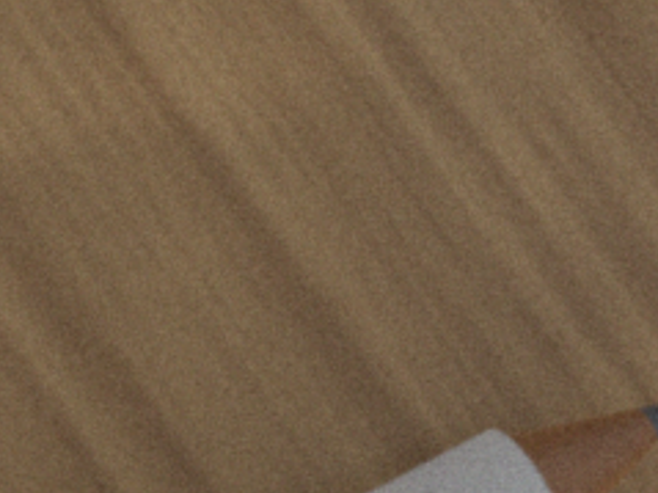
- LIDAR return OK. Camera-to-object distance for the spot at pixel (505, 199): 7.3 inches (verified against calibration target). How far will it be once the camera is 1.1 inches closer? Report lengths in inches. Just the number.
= 6.2
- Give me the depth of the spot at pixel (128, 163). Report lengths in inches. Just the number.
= 6.8
